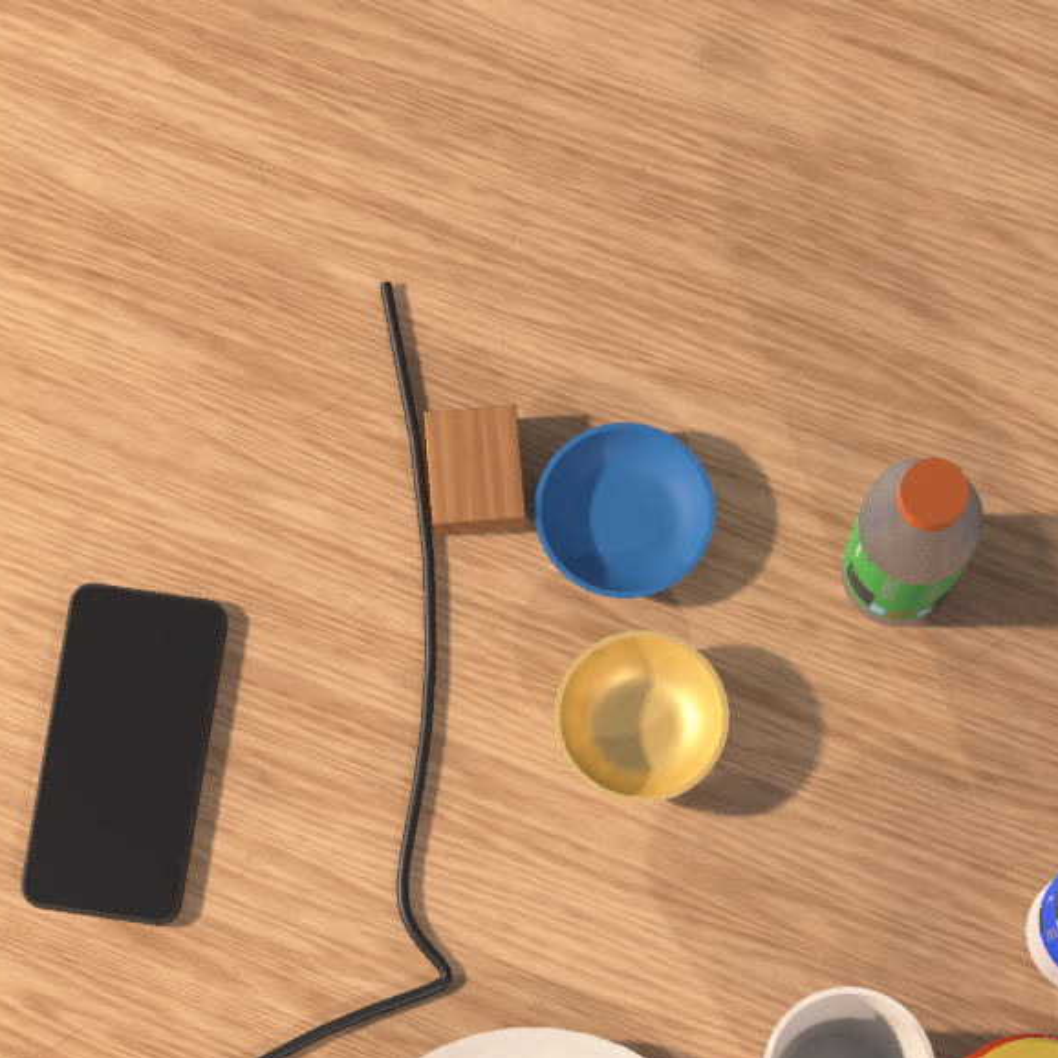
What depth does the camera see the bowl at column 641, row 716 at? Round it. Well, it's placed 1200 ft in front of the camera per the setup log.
1200 ft can't be right. It looks like about 5 ft.
